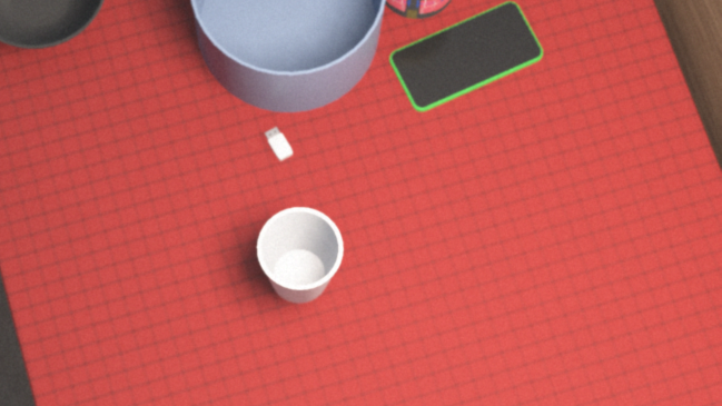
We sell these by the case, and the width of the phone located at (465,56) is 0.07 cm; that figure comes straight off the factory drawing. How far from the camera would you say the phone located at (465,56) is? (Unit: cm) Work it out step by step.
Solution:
0.07 cm can't be right, so I'll go by the picture.
Real size ≈ 7.2 cm
Edges: (453, 26), (479, 86)
Apparent size = √((479 - 453)² + (86 - 26)²) = 65 px
Focal length ≈ 2120 px
Distance from the camera = focal length × real size / apparent size = 2120 × 7.2 / 65 = 234.8 cm
